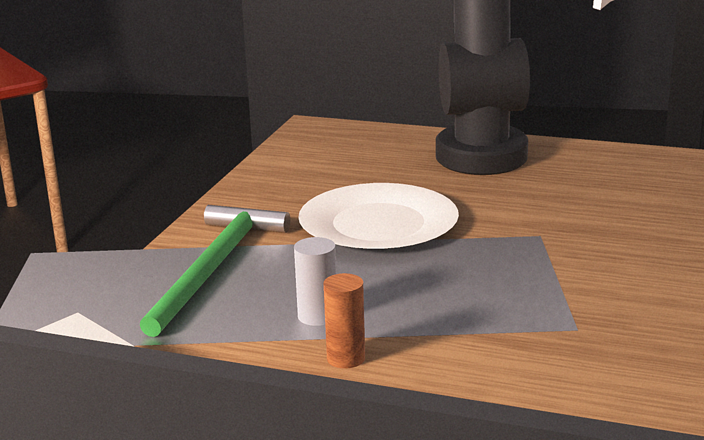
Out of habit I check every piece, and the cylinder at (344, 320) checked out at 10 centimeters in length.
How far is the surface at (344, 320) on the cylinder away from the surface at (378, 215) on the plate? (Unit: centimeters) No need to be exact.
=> 38 centimeters
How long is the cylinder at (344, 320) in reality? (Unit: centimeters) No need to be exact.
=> 10 centimeters
